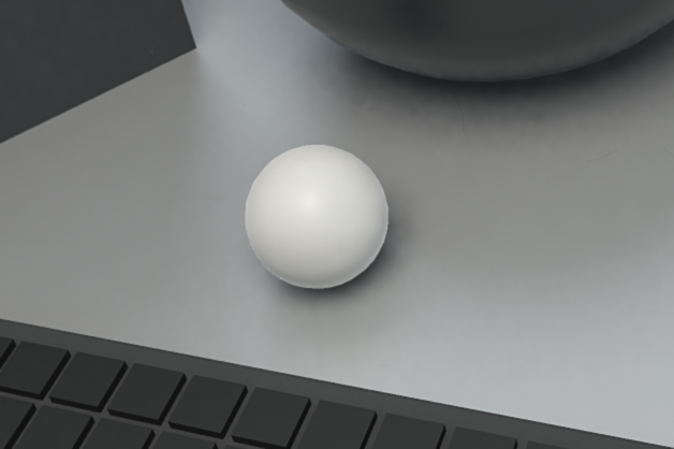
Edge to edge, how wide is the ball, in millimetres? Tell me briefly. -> Somewhere near 42 millimetres.
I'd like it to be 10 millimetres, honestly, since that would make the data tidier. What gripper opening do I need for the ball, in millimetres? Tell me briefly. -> 42 millimetres
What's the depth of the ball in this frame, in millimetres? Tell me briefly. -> About 371 millimetres.
